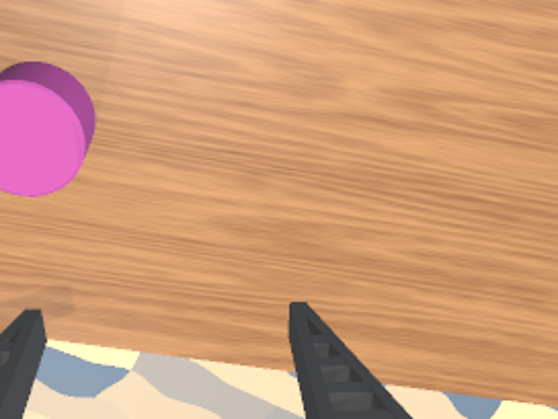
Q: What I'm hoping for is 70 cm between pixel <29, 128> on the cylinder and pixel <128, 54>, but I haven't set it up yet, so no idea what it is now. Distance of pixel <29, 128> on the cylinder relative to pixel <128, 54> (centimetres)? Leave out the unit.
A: 3.6
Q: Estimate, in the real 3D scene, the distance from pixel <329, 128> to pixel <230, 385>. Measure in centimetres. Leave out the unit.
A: 10.9
